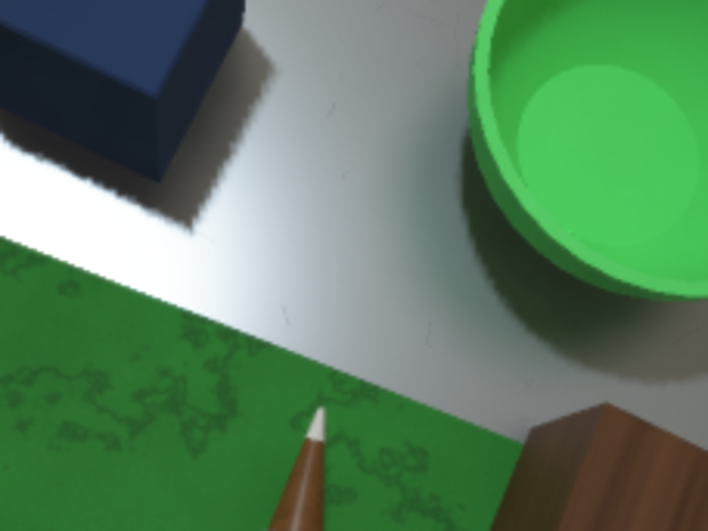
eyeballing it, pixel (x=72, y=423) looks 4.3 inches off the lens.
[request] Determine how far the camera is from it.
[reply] ~8.4 inches.
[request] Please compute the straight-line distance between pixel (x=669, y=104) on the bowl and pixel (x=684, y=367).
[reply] ~2.6 inches.
